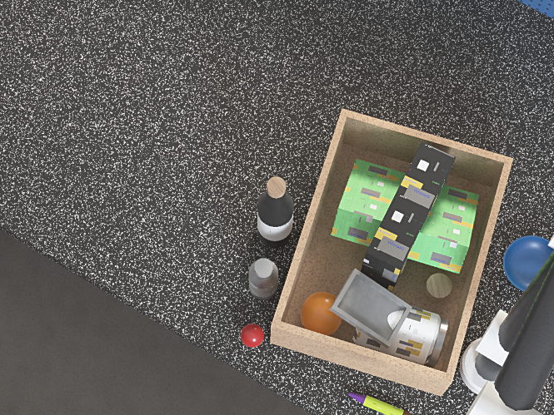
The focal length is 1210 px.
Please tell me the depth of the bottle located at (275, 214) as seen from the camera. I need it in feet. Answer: Approximately 6.4 feet
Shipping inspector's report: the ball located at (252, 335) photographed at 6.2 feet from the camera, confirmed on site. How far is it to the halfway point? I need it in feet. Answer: 3.1 feet
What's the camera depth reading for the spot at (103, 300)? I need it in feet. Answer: Approximately 9.3 feet
